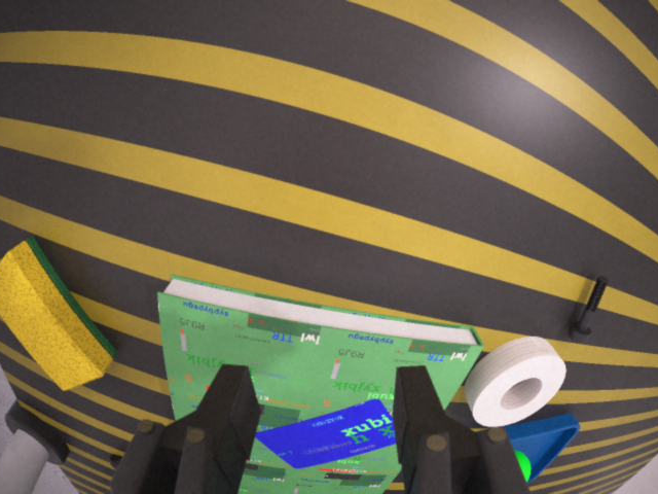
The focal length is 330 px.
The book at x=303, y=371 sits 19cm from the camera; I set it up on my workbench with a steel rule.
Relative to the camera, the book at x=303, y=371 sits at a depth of 19cm.
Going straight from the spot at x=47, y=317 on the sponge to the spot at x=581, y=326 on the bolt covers 38cm.
